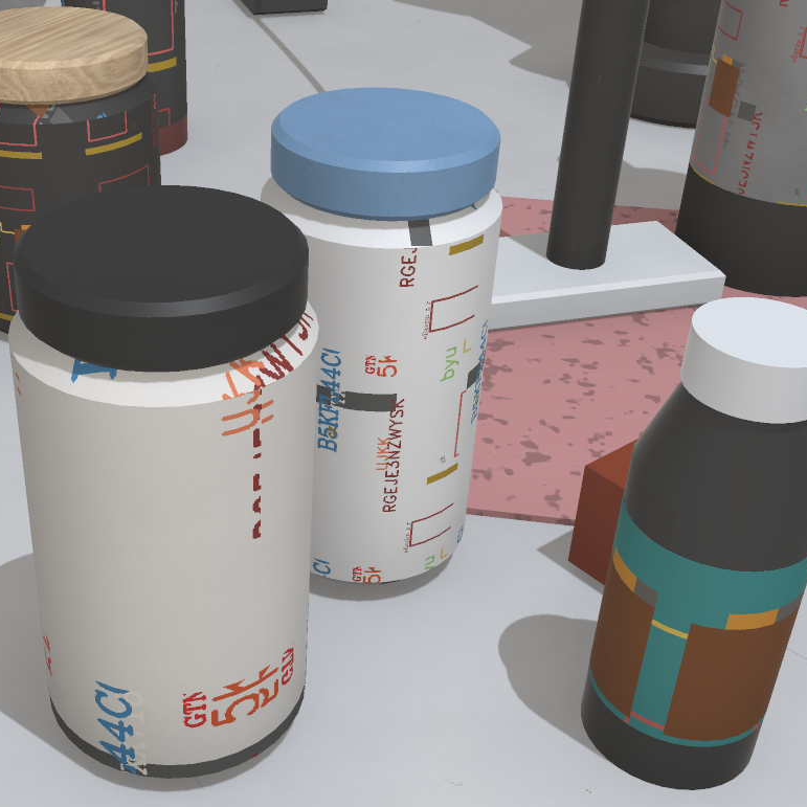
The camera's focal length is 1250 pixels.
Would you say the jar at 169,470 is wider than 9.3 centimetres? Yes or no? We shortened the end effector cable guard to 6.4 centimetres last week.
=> no
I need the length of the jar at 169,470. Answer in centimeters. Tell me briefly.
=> 13.7 centimetres or so.
